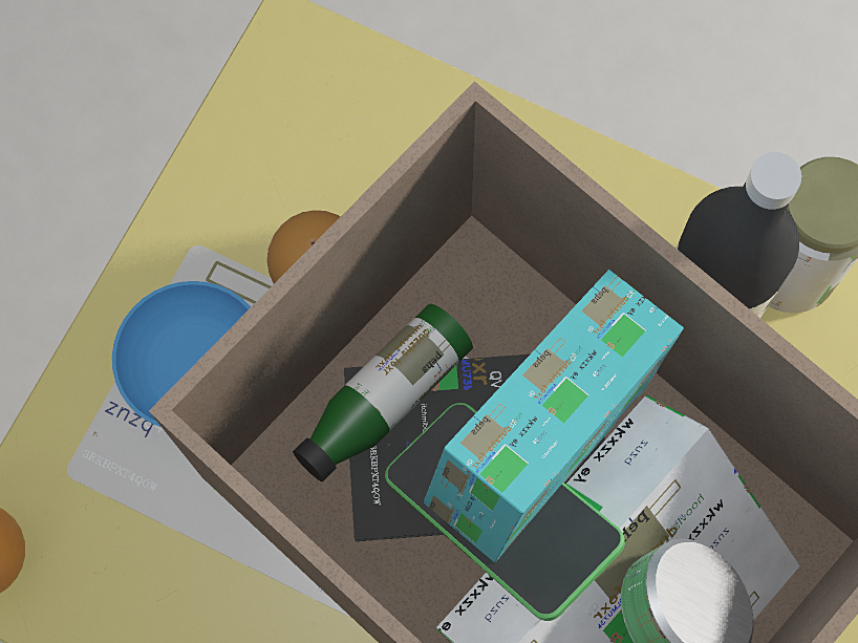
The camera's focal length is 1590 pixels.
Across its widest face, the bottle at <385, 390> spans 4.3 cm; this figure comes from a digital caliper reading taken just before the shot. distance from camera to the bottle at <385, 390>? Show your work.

True span = 4.3 cm (your figure)
Edges: (359, 372), (403, 417)
Apparent span = √((403 − 359)² + (417 − 372)²) = 63 px
Distance = focal length × true span ÷ apparent span = 1590 × 4.3 ÷ 63 = 108.5 cm
